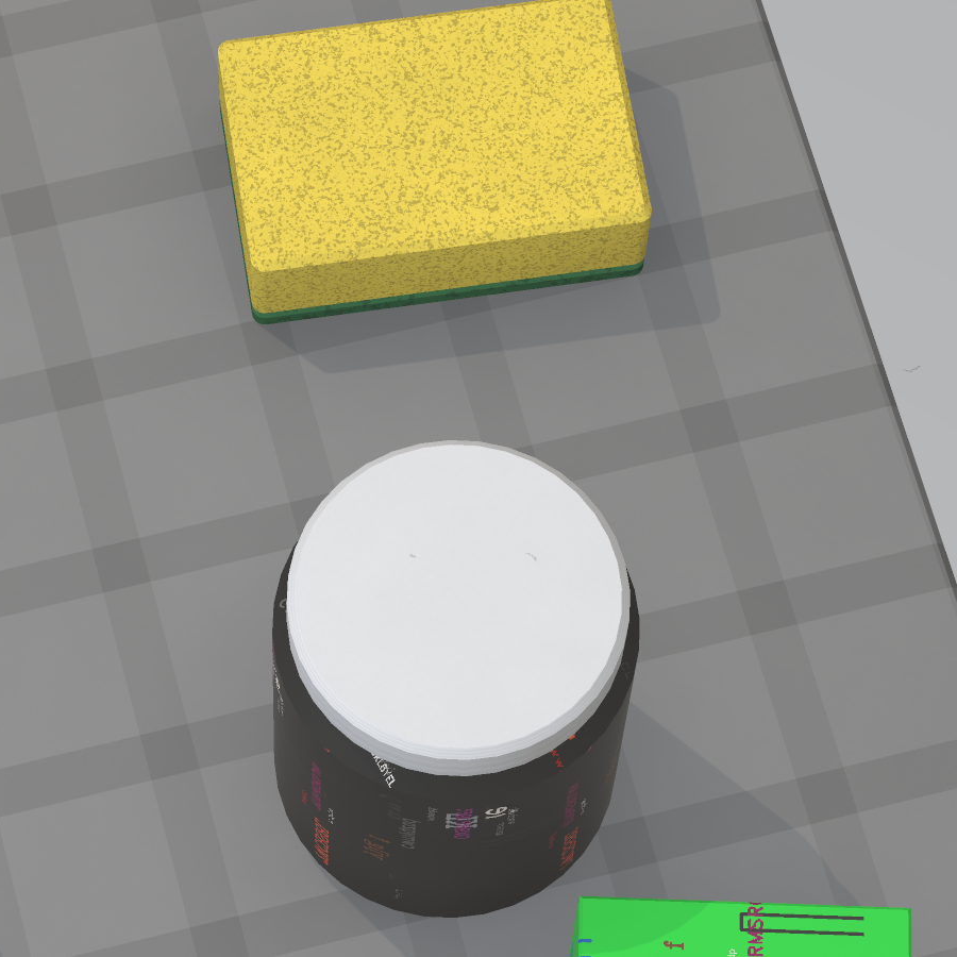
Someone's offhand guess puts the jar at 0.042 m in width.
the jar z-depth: 1.054 m.
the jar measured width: 0.083 m.
